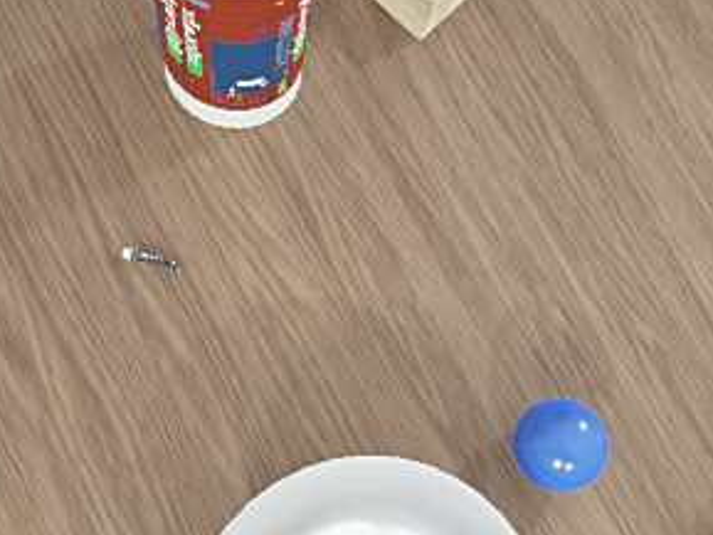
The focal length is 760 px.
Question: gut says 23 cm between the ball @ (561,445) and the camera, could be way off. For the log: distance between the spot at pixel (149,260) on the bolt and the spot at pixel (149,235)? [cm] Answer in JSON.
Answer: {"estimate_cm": 1.4}

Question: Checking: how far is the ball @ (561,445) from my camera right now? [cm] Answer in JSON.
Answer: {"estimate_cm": 29.7}

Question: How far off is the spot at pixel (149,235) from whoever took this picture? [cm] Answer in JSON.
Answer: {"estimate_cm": 33.8}

